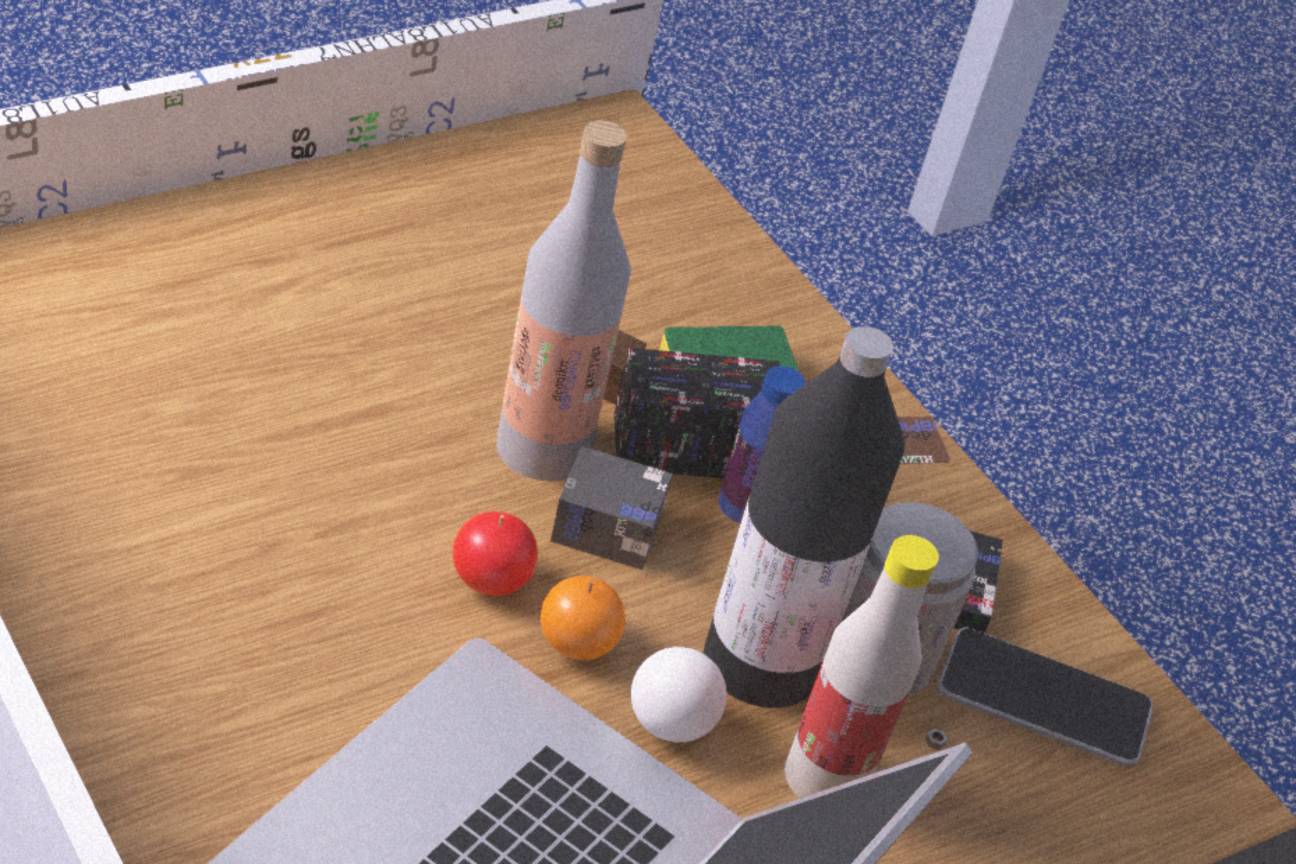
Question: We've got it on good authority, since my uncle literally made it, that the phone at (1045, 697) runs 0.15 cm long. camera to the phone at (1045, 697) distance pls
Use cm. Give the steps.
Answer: 0.15 cm can't be right, so I'll go by the picture.
Actual size ~ 15.0 cm
Edge pixels: (947, 660), (1144, 734)
Apparent size = sqrt((1144 - 947)**2 + (734 - 660)**2) = 210 px
Focal length ~ 2140 px
Depth = focal length * actual size / apparent size = 2140 * 15.0 / 210 = 152.9 cm
